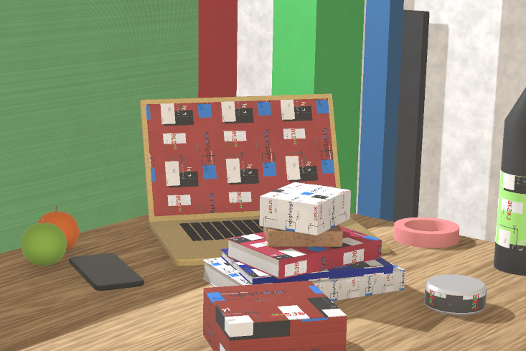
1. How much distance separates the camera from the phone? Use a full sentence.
The distance between the lens and the phone is 1.72 meters.
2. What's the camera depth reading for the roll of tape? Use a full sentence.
Seen from the camera, the roll of tape lies at a depth of 1.89 meters.
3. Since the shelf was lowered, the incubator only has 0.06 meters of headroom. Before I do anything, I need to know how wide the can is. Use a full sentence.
The true width of the can is 0.08 meters.
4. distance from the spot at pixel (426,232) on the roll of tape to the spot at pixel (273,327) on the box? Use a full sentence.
The Euclidean distance from the spot at pixel (426,232) on the roll of tape to the spot at pixel (273,327) on the box measures 0.62 meters.
